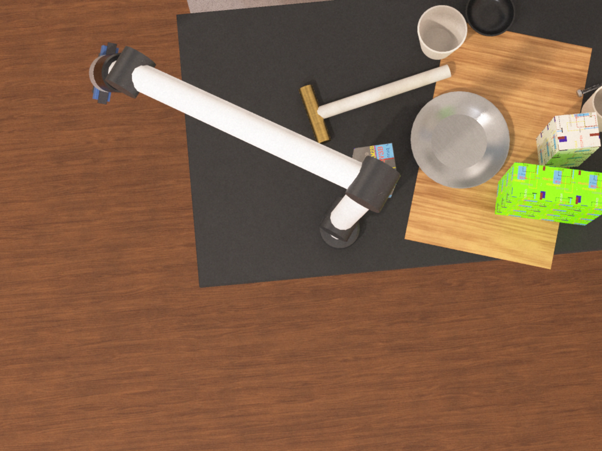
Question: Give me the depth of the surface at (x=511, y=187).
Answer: 2.4 meters.

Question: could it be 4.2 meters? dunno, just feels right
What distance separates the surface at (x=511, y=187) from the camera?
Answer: 2.4 meters.

